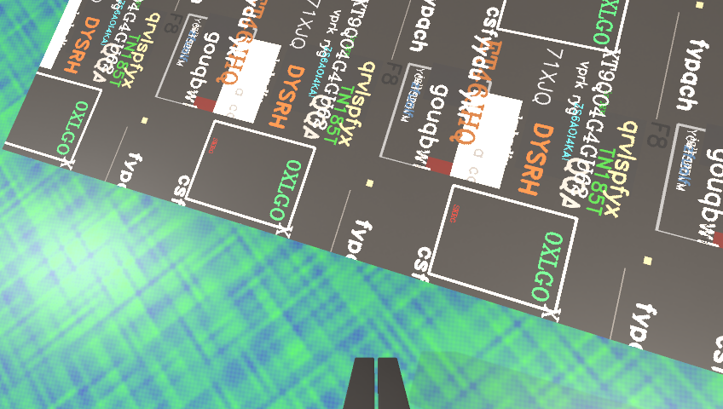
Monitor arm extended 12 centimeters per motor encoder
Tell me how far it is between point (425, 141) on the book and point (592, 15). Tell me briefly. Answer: About 6 centimeters apart.
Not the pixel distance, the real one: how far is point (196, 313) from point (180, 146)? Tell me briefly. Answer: My estimate is 5 centimeters.
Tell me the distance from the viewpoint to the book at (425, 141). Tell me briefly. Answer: 10 centimeters.
